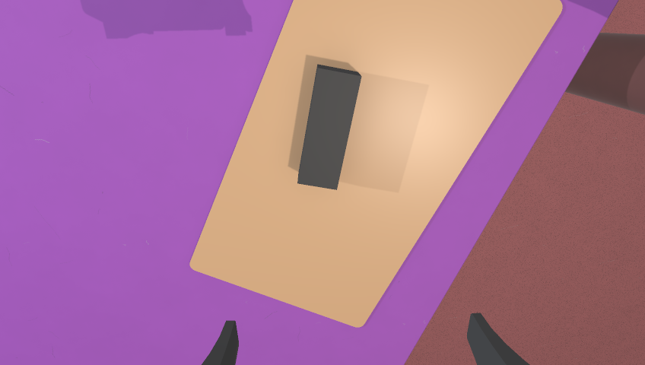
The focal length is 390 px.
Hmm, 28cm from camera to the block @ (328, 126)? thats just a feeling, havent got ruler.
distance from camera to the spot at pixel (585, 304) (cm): 141.7
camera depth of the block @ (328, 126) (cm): 38.8
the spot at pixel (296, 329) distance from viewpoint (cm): 53.1
